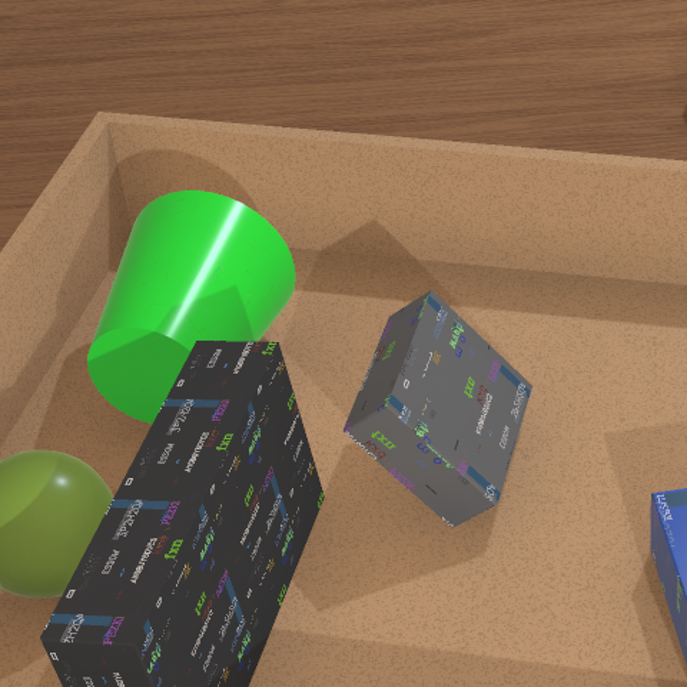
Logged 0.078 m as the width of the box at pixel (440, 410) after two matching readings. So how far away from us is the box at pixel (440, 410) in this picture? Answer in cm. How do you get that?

Actual size: about 7.8 cm, as given
Edge pixels: (375, 350), (507, 467)
Size in pixels = sqrt((507 - 375)^2 + (467 - 350)^2) = 176 px
Focal length: about 1790 px
Distance from the camera = focal length * actual size / size in pixels = 1790 * 7.8 / 176 = 79.3 cm
